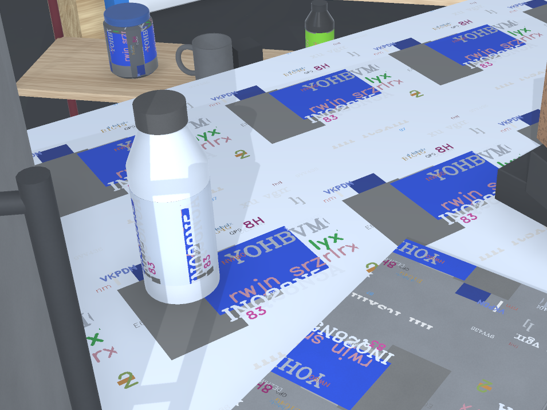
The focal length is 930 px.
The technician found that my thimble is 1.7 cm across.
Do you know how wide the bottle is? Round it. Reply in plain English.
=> Approximately 5 cm.
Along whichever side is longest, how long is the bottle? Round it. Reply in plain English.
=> About 14 cm, I think.
